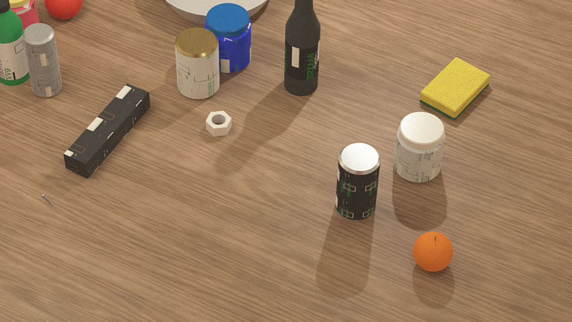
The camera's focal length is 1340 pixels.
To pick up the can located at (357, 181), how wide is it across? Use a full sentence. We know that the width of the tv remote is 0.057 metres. The true width of the can located at (357, 181) is 0.06 metres.
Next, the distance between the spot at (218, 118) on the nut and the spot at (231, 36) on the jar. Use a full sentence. Measured in 3D, the distance from the spot at (218, 118) on the nut to the spot at (231, 36) on the jar is 0.15 metres.
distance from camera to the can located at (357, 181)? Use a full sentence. The camera depth at the can located at (357, 181) is 2.09 metres.
